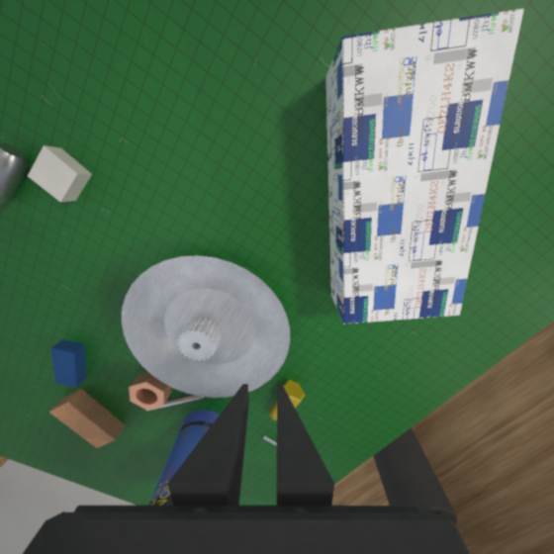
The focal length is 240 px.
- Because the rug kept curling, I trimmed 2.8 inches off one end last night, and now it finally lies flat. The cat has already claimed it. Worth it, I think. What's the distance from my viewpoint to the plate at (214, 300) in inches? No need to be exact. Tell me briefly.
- Roughly 9 inches.
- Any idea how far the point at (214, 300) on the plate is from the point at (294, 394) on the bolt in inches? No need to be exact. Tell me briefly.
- I get 5 inches.
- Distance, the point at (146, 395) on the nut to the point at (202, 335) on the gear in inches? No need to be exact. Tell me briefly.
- About 5 inches, straight-line.
